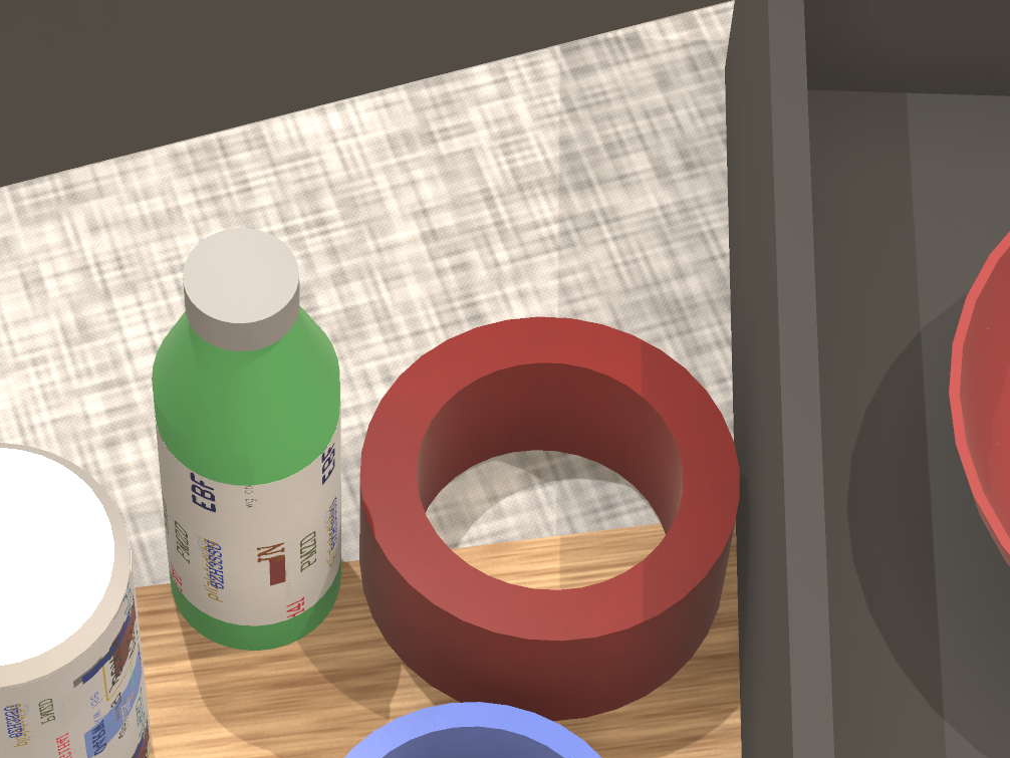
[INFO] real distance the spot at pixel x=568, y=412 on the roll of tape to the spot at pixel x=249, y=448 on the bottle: 14 cm
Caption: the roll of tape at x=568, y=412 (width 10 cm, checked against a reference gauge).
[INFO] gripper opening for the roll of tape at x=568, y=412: 10 cm
